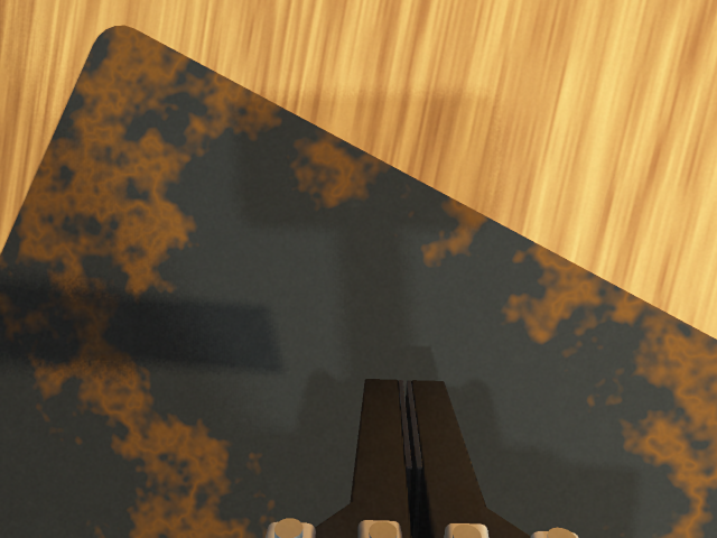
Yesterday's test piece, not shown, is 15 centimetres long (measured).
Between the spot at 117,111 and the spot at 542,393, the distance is 17.4 centimetres.
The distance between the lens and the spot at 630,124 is 17.4 centimetres.
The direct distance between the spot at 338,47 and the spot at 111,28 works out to 8 centimetres.
